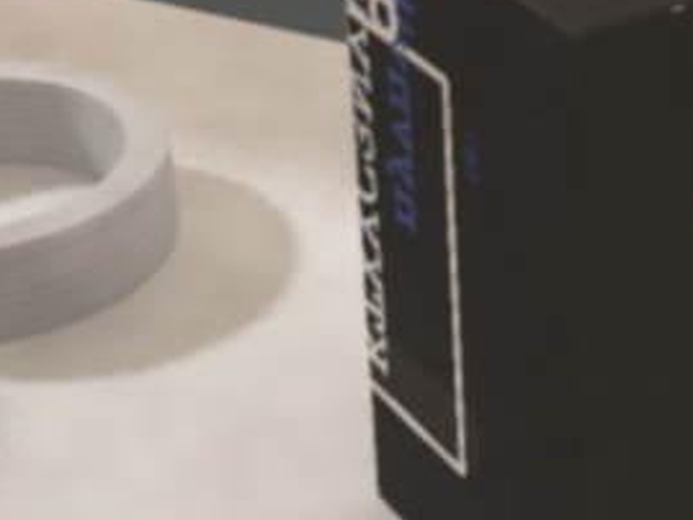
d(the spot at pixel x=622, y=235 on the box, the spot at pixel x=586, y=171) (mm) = 15
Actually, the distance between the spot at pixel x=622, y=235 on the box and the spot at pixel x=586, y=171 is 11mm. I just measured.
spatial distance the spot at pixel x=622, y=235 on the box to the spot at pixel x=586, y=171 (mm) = 11
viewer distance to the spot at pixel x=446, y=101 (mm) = 305
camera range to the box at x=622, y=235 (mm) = 287
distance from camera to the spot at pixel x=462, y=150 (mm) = 305
